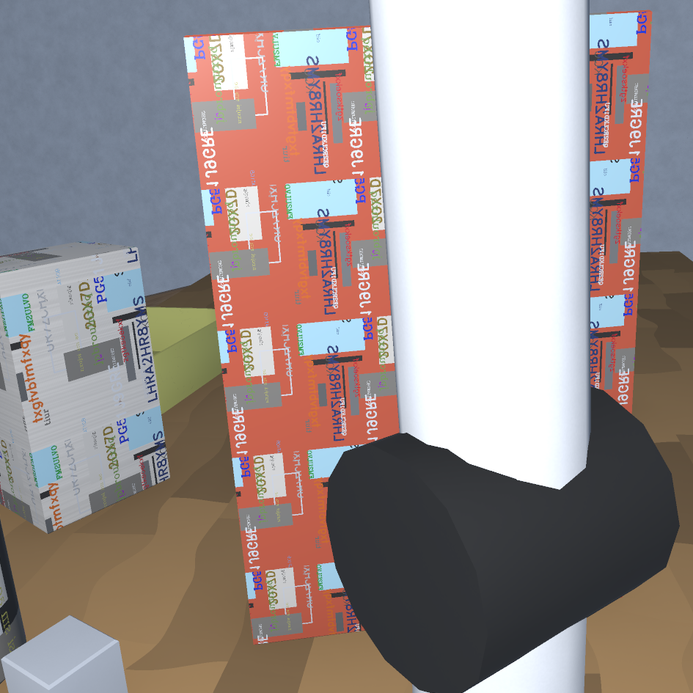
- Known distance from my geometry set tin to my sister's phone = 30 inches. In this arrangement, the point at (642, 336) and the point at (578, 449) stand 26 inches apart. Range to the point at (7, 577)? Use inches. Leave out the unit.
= 13.9
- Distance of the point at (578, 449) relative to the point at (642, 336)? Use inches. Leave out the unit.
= 26
